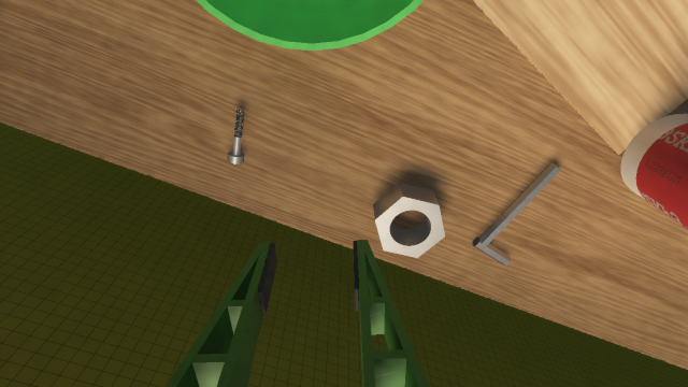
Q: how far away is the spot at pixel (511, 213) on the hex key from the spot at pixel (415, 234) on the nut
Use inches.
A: About 2.4 in.
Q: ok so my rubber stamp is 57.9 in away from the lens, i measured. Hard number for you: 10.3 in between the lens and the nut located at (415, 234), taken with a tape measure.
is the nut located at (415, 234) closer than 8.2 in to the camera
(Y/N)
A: N.
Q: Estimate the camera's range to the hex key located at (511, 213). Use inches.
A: About 10.1 in.
